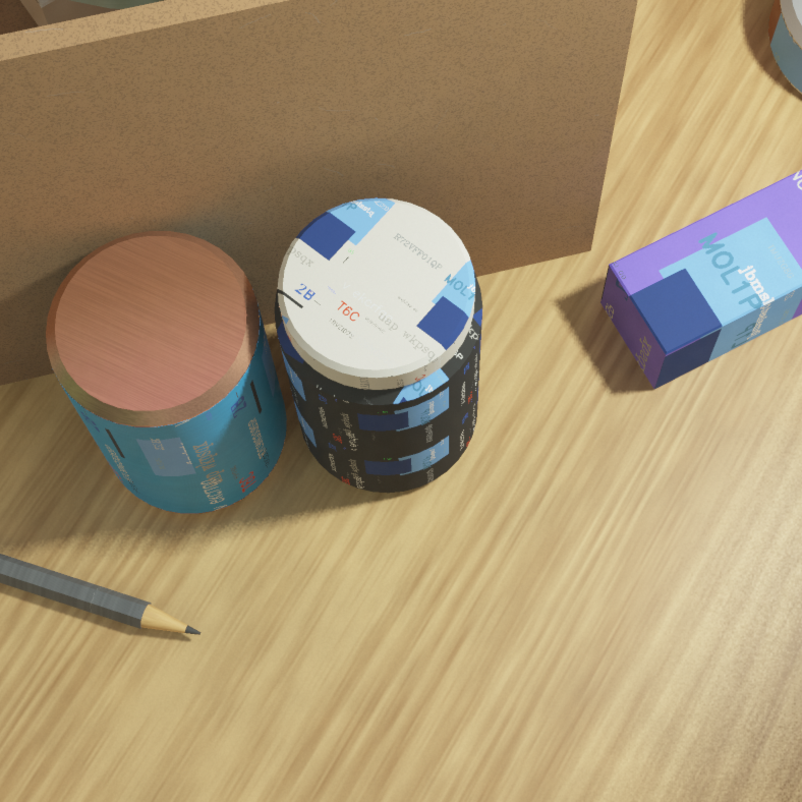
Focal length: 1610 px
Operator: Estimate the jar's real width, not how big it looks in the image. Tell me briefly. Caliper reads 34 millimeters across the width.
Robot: Using the given value, 34 millimeters.
